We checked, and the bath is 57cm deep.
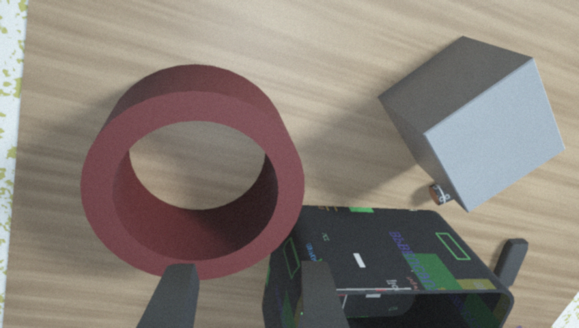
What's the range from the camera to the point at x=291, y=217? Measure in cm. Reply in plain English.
In camera coordinates, the point at x=291, y=217 has a depth of 20.8cm.

